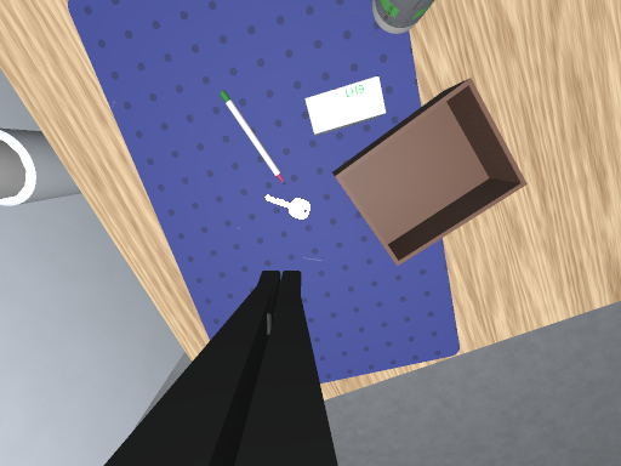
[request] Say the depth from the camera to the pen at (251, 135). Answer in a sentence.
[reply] Along the camera's viewing axis, the pen at (251, 135) is 331 mm out.
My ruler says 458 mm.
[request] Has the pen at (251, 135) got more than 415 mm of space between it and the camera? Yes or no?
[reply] yes
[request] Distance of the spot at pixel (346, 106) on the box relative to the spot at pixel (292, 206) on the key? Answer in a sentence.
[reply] The distance from the spot at pixel (292, 206) on the key to the spot at pixel (346, 106) on the box is 181 mm.
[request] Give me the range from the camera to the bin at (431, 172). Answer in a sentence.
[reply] Along the camera's viewing axis, the bin at (431, 172) is 474 mm out.
